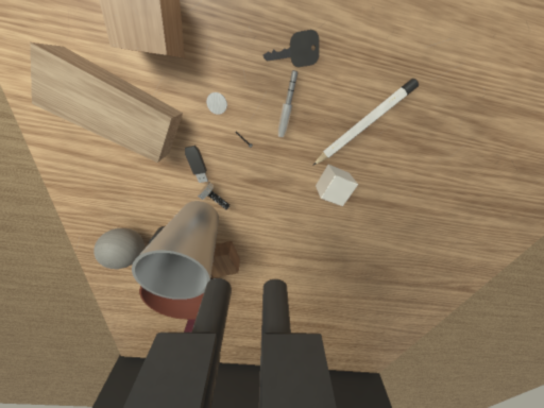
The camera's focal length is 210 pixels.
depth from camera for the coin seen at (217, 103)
21.6 cm
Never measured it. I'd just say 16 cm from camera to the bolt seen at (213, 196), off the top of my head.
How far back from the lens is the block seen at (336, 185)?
23.5 cm
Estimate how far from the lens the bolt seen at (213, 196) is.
26.1 cm
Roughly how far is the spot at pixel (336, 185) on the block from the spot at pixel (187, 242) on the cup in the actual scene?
17.1 cm
